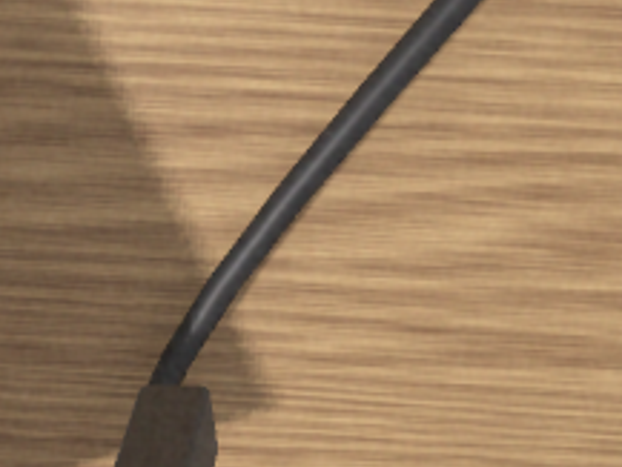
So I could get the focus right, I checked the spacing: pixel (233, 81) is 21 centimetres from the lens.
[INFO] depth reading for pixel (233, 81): 21 centimetres.
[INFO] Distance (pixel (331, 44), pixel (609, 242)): 6 centimetres.
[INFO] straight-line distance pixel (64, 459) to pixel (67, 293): 4 centimetres.
